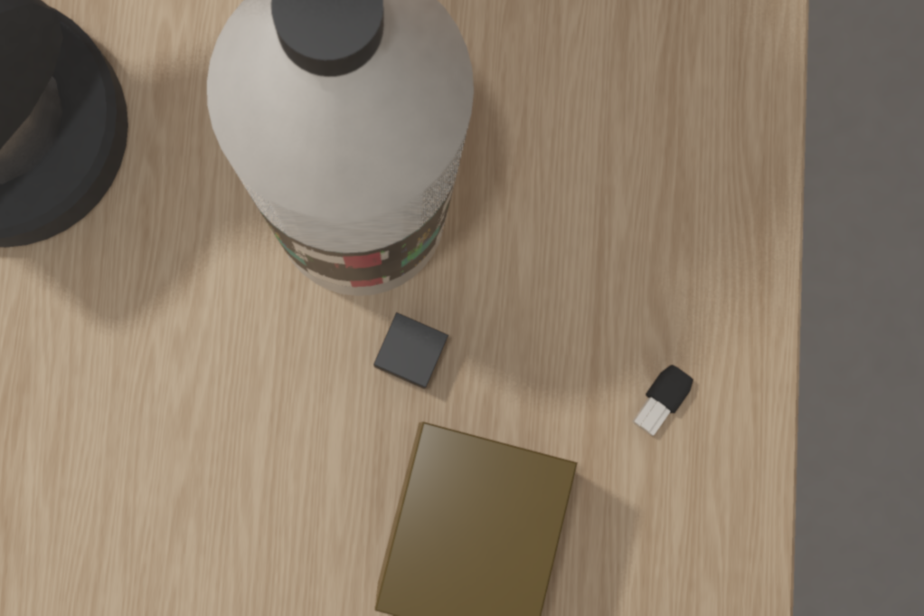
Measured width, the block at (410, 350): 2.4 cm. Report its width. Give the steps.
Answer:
True span ~ 2.4 cm (your figure)
No estimate is needed, so the answer is 2.4 cm.
